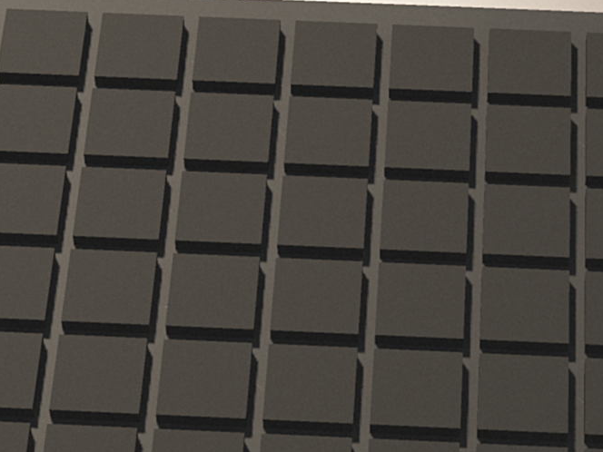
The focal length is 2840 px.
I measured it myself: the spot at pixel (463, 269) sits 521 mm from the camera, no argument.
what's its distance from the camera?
Based on your figure, 521 mm.
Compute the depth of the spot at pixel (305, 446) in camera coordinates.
That's 499 mm.
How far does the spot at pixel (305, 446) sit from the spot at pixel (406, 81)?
I get 84 mm.
